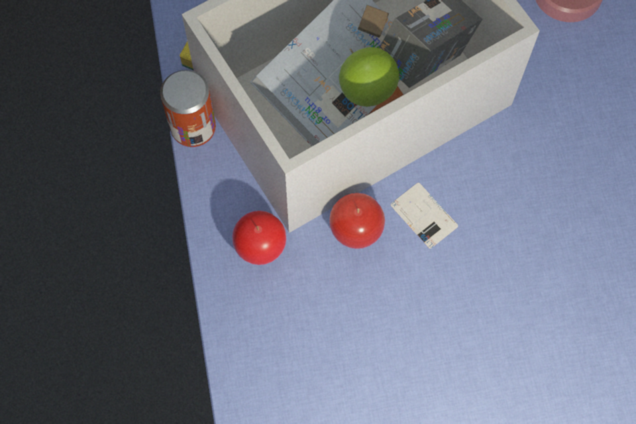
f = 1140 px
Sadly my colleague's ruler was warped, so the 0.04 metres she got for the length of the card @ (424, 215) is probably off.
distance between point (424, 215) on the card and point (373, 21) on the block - 0.28 metres.
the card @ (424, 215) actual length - 0.08 metres.
